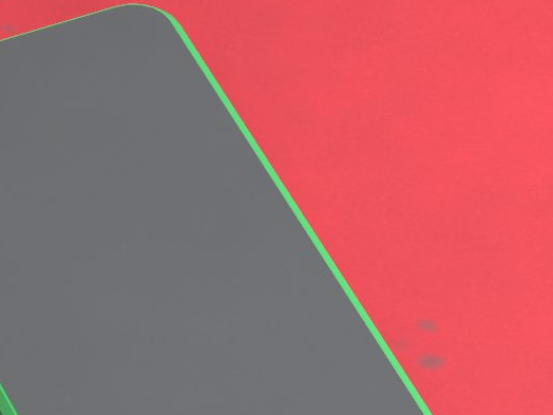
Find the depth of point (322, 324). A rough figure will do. Roughly 84 centimetres.
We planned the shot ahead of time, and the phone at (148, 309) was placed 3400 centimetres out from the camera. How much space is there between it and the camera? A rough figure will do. Roughly 84 centimetres. The 3400 centimetres figure must have the wrong number or unit.
